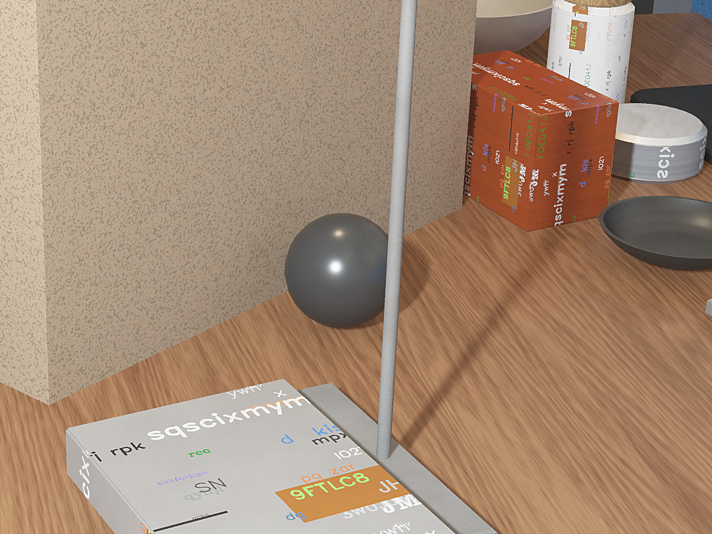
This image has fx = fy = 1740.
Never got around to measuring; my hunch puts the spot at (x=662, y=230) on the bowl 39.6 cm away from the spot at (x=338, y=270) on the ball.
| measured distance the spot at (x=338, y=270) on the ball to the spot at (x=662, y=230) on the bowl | 28.4 cm |
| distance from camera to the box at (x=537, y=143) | 113 cm |
